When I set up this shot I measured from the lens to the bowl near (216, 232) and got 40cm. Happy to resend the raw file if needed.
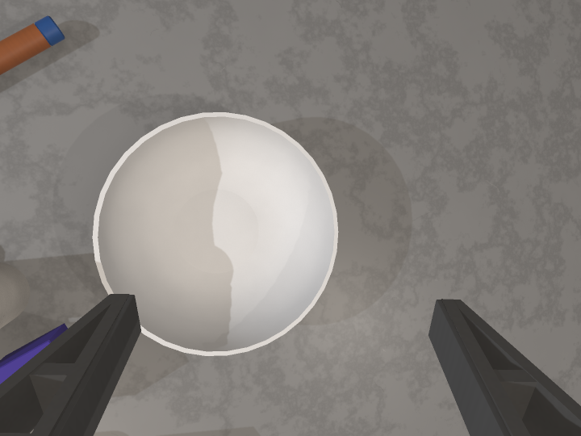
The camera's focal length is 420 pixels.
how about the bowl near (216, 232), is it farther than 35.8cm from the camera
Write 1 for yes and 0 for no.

1

